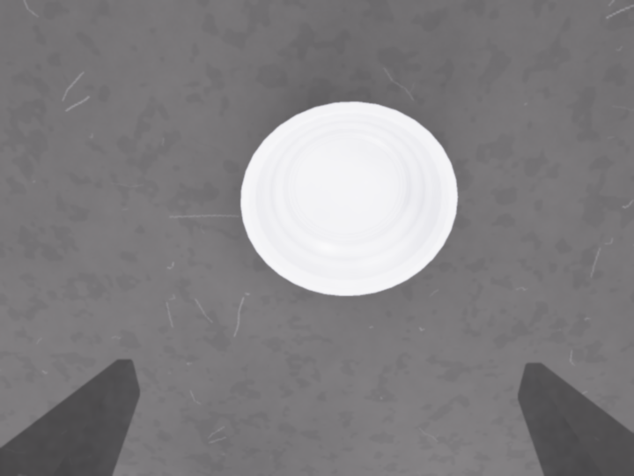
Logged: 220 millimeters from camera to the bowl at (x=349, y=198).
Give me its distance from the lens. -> 220 millimeters
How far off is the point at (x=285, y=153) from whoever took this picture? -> 203 millimeters
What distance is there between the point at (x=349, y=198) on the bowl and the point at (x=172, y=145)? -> 81 millimeters
